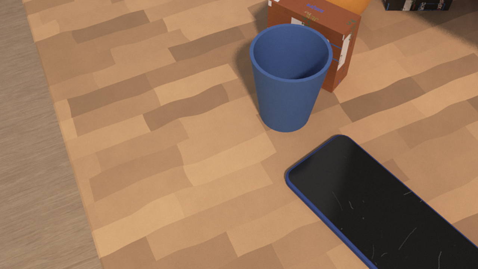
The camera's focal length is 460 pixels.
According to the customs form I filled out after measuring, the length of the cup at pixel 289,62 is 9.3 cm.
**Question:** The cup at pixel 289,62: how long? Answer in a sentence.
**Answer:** It's 9.3 cm long.

